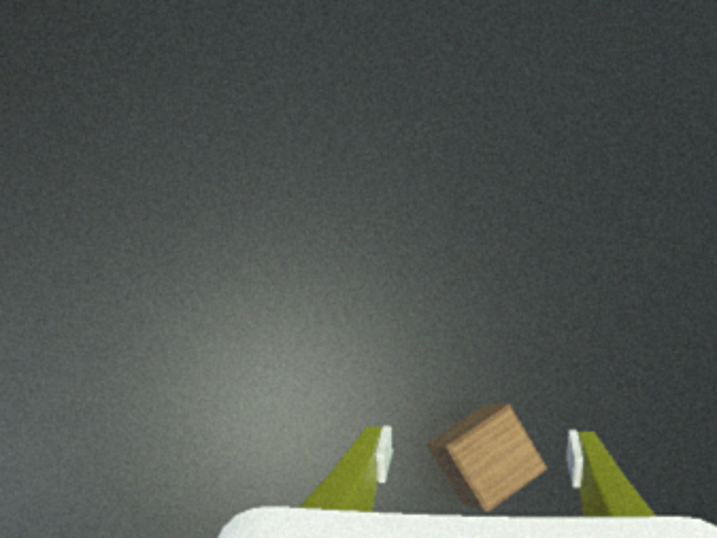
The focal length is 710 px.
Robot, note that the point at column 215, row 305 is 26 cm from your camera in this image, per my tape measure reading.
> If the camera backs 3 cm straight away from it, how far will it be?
29 cm
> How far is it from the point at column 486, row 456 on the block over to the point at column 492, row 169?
12 cm
